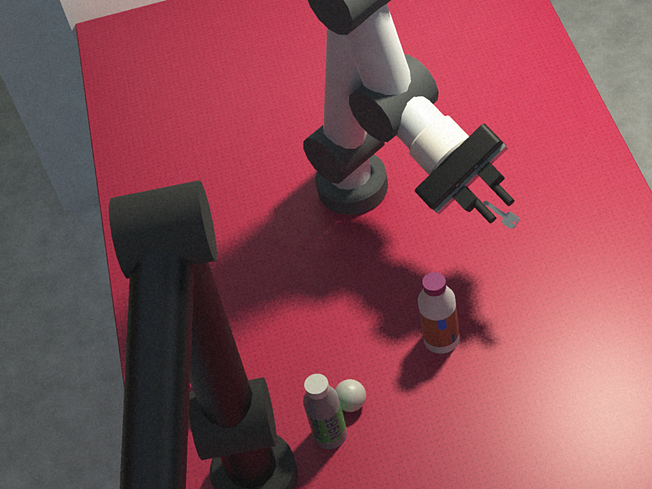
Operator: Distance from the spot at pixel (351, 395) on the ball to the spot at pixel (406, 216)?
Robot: 0.34 m.
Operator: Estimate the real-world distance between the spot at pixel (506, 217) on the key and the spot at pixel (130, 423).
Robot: 0.63 m.
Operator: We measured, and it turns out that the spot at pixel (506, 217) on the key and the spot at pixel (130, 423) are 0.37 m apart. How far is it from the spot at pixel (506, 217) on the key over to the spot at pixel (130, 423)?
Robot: 0.37 m.
